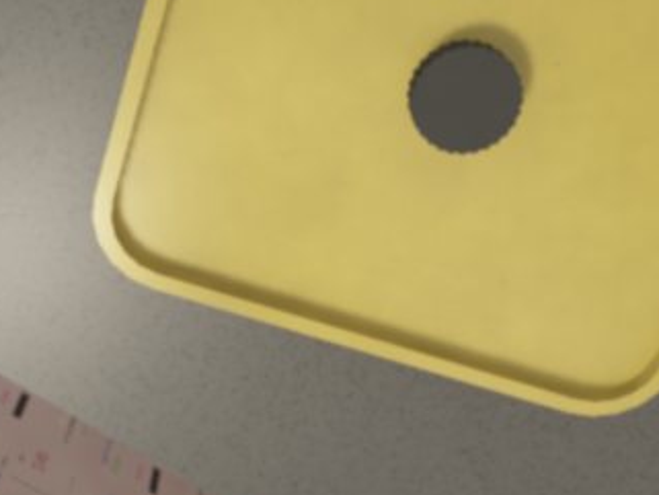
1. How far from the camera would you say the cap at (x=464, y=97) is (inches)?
14.5
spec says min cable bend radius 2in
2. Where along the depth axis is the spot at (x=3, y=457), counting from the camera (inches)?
30.6
